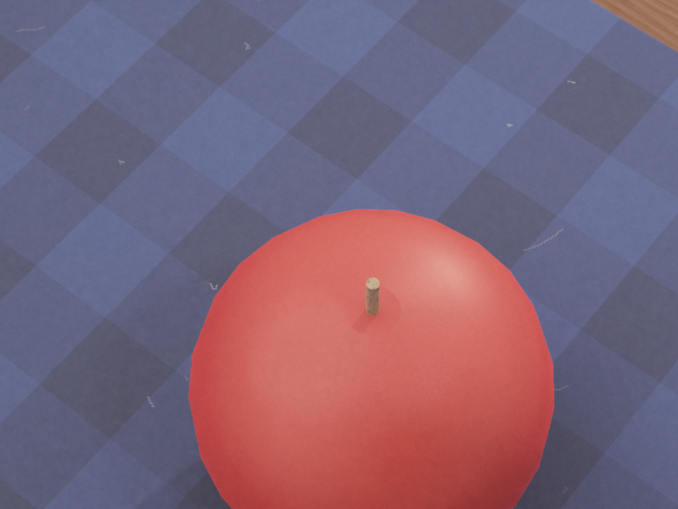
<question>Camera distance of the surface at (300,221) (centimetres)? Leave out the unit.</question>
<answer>41.9</answer>
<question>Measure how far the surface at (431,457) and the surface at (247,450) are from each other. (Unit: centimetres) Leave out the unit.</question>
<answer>3.5</answer>
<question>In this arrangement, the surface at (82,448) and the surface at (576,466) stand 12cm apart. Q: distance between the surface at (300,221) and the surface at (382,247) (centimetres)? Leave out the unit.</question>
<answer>9.1</answer>
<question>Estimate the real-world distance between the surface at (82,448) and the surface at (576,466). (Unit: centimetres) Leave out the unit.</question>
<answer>12</answer>
